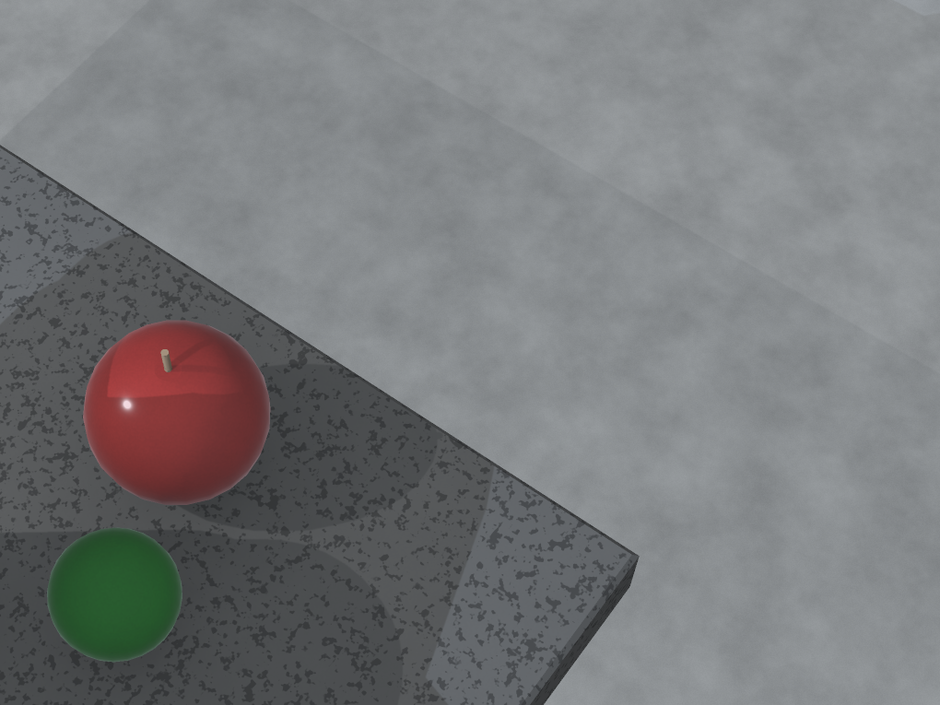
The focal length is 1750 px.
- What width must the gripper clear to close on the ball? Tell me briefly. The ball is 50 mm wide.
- 50 mm wide.
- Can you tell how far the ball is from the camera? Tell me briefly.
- 647 mm from the camera.
